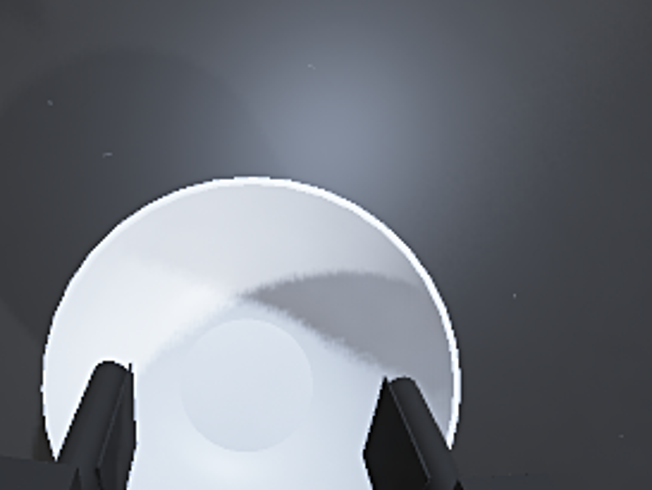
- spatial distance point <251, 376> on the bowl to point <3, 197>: 17 cm
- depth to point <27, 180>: 24 cm
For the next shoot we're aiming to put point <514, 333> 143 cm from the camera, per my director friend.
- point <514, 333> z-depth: 28 cm
